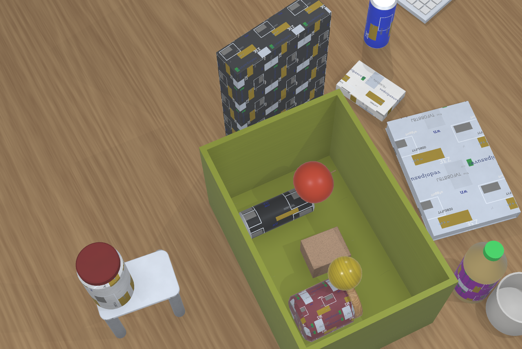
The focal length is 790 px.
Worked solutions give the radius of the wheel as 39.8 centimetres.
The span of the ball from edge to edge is 5.6 centimetres.
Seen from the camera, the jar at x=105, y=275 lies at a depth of 116.7 centimetres.
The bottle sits 127.3 centimetres from the camera.
